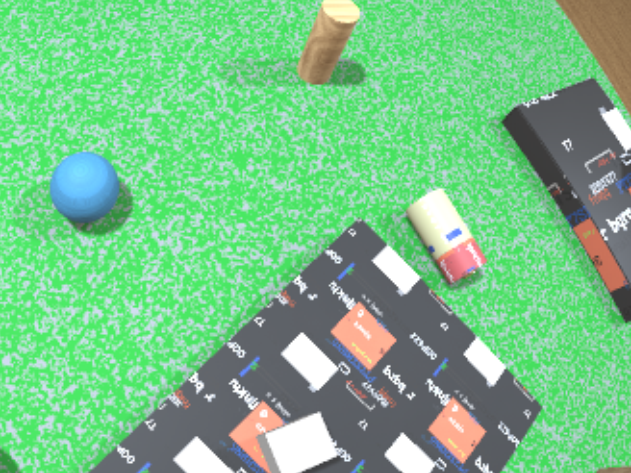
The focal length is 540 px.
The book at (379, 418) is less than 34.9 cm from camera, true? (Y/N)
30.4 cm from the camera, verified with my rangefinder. Y.
